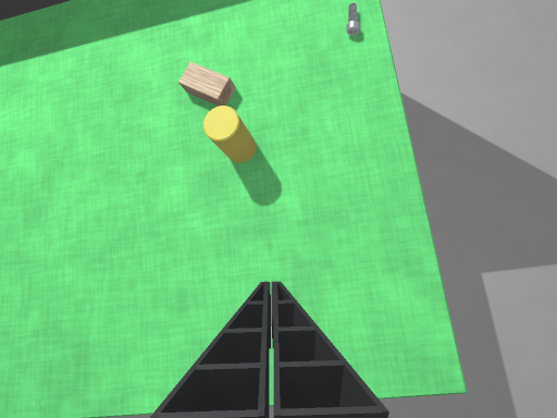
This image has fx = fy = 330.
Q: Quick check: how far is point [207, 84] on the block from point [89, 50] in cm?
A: 21
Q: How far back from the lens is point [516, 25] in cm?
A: 100.8
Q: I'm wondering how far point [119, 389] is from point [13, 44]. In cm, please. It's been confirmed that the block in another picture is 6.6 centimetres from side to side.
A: 51.5
